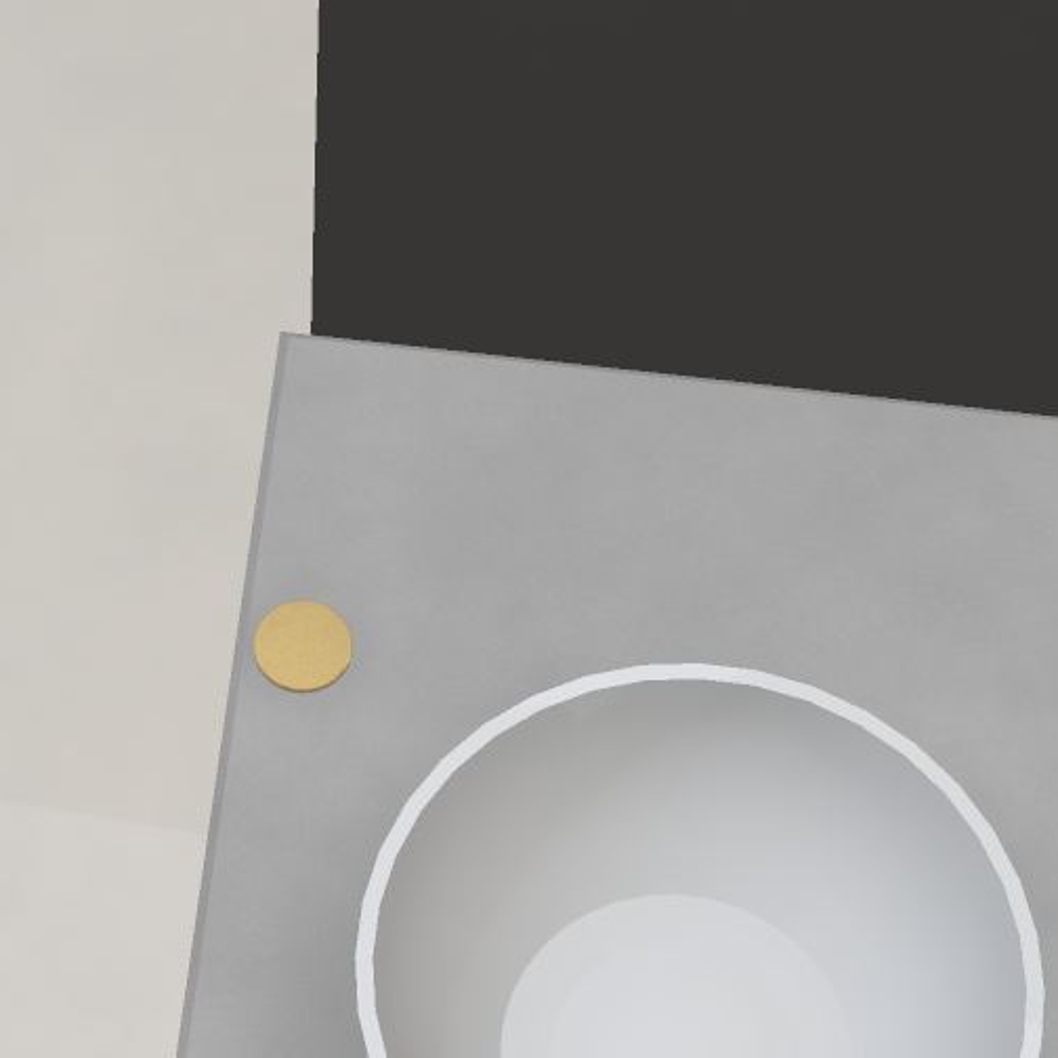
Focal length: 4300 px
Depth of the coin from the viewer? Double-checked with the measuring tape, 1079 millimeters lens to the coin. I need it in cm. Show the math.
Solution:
Depth = 107.9 cm (given)
So the depth is 107.9 cm.
